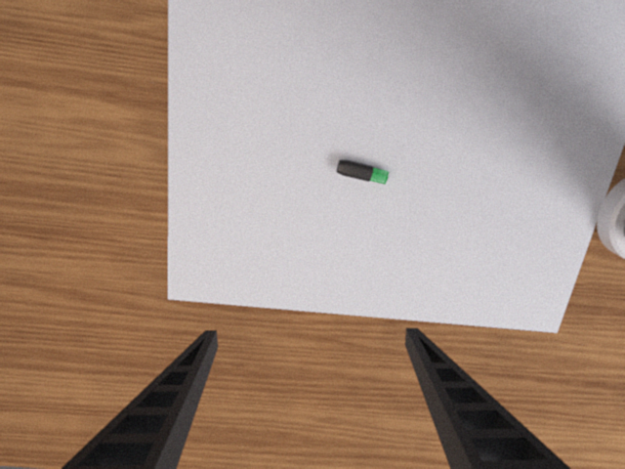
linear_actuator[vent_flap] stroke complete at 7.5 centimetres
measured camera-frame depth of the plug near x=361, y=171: 37.4 centimetres.
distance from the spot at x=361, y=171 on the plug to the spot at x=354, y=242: 7.4 centimetres.
